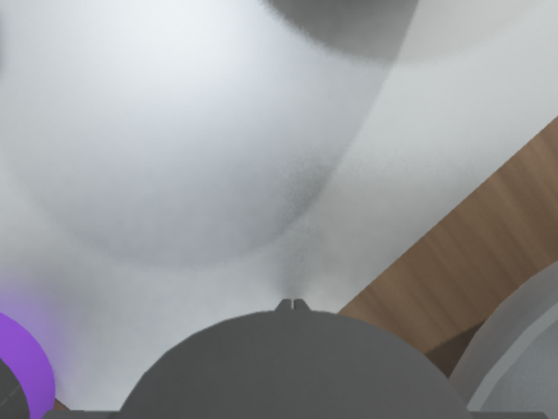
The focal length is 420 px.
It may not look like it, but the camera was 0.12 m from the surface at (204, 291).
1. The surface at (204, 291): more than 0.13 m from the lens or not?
No.
